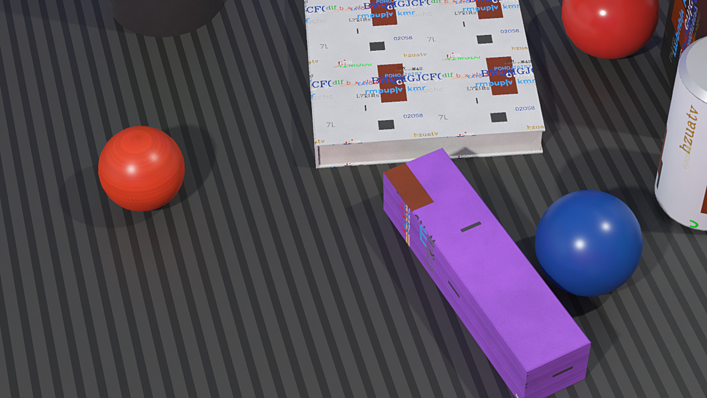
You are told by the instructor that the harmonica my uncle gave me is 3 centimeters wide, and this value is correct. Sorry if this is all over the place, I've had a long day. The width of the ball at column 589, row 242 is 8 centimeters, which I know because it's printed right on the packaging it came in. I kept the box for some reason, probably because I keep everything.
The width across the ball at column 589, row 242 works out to 8 centimeters.
